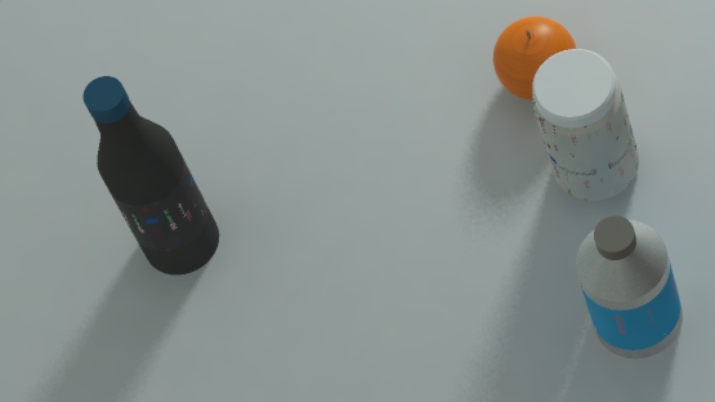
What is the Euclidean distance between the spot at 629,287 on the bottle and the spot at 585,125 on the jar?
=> 14 centimetres.
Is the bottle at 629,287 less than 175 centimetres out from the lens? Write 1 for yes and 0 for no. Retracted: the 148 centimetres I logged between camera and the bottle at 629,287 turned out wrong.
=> 0.
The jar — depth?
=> 249 centimetres.
